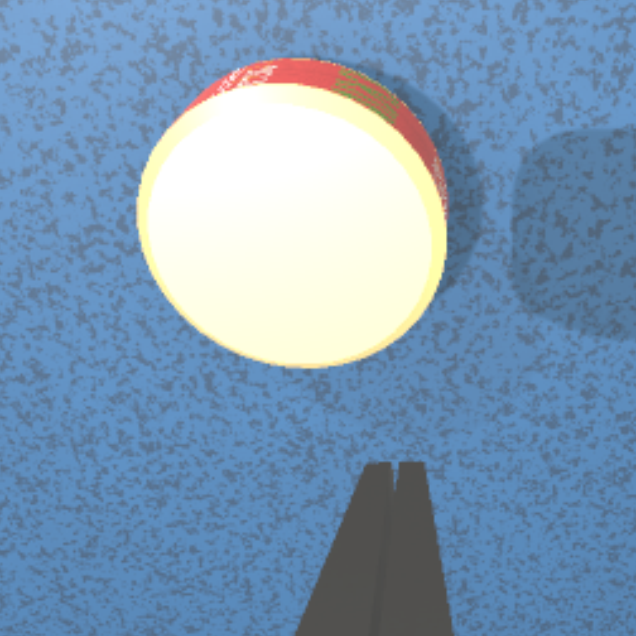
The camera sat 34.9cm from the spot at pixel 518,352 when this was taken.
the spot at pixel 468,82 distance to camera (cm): 29.9
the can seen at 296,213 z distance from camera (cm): 28.7
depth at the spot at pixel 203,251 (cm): 29.9
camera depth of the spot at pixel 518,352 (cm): 34.9
